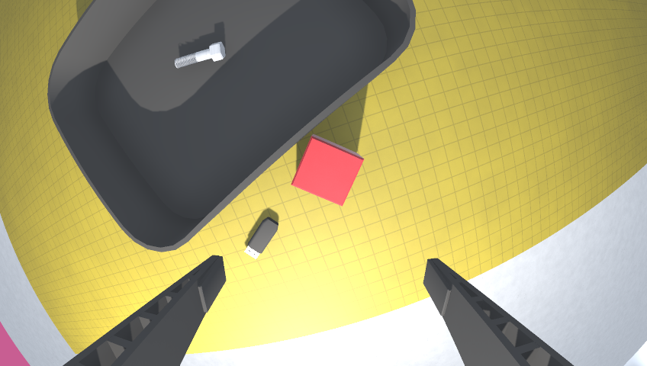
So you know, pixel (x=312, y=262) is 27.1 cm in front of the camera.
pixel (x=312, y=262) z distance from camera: 27.1 cm.
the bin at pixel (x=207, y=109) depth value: 23.5 cm.
